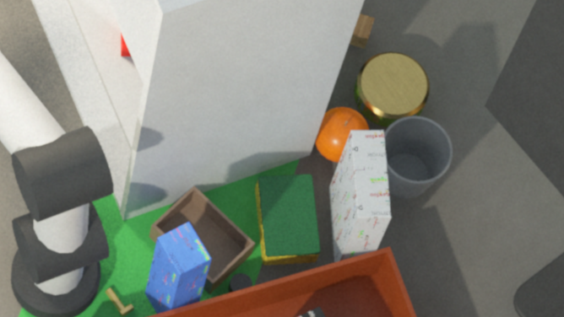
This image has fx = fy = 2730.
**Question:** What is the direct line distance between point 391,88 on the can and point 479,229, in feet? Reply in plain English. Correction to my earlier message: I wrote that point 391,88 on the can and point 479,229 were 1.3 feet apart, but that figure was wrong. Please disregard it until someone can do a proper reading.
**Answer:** Approximately 0.6 feet.

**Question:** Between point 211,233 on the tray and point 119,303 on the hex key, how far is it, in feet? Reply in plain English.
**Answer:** Approximately 0.4 feet.

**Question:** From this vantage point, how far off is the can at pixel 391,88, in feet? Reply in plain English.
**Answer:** 10.4 feet, roughly.

